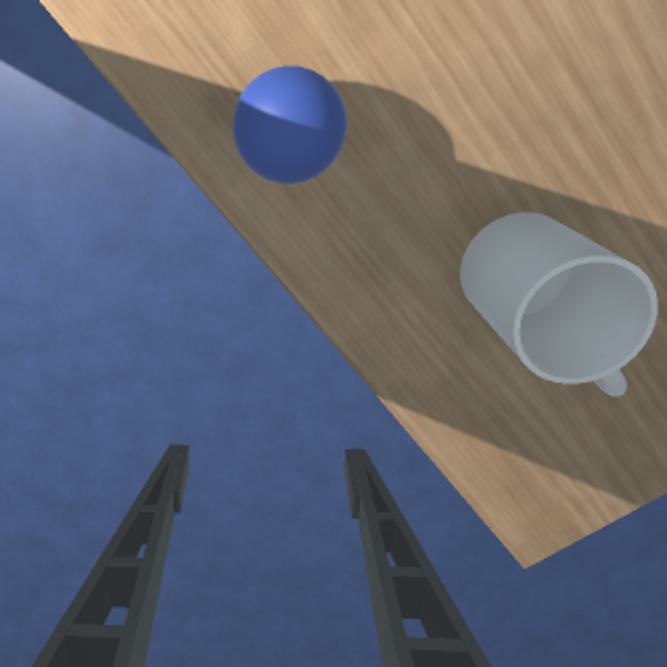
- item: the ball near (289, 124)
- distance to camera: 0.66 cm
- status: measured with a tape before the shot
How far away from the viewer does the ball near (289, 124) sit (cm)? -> That 0.66 cm doesn't fit this picture. I'd estimate 27 cm.
